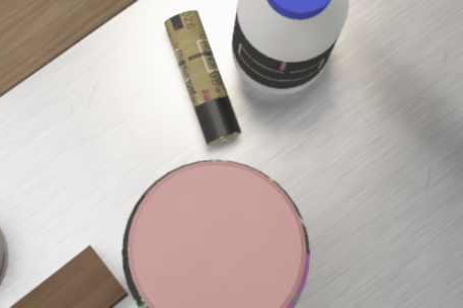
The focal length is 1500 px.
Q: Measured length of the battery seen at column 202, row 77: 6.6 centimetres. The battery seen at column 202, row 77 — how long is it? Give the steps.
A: Actual span ≈ 6.6 cm (from the question)
So the length is 6.6 cm.
